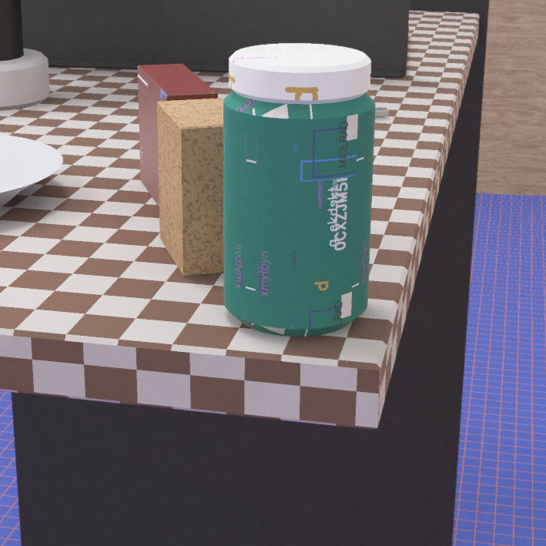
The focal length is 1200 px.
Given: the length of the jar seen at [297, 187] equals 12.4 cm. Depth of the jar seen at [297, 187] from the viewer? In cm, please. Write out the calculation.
True size ≈ 12.4 cm, as given
Edge pixels: (299, 43), (299, 336)
Size in the image = 336 - 43 = 293 px
Depth = focal length × true size / size in the image = 1200 × 12.4 / 293 = 50.8 cm
